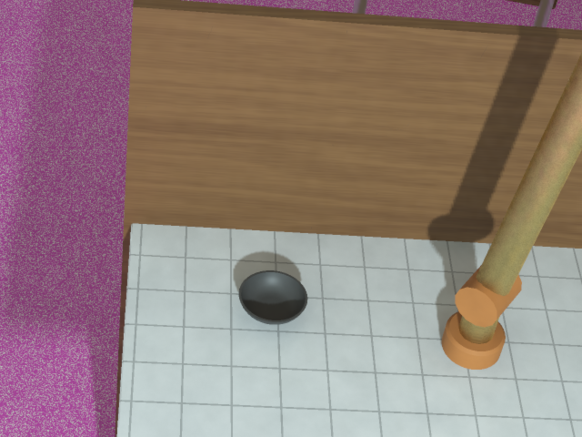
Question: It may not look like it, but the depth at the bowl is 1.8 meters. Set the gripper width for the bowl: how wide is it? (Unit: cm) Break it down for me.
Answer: Distance ≈ 180.0 cm, as given
Endpoints: (239, 297), (306, 297)
Span in pixels = 306 − 239 = 67 px
Focal length ≈ 1350 px
Physical span = distance × span in pixels ÷ focal length = 180.0 × 67 ÷ 1350 = 8.9 cm
